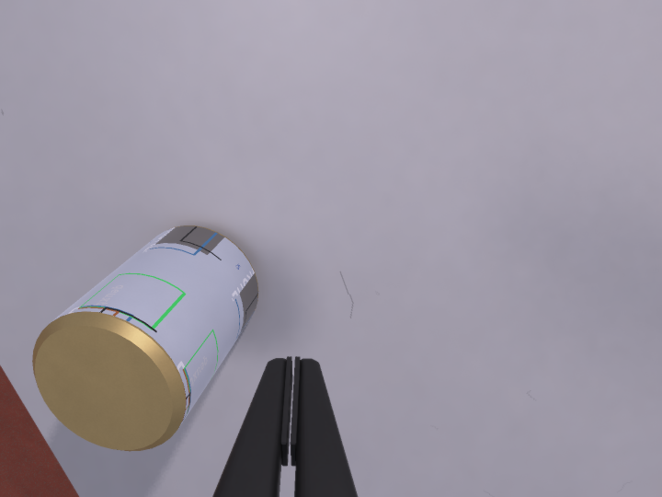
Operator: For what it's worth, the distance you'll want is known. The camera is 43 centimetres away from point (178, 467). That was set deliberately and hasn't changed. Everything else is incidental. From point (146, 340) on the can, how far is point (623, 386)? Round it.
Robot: 25 centimetres
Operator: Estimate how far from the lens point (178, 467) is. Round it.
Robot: 43 centimetres
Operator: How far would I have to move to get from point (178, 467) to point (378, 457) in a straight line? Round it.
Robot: 14 centimetres
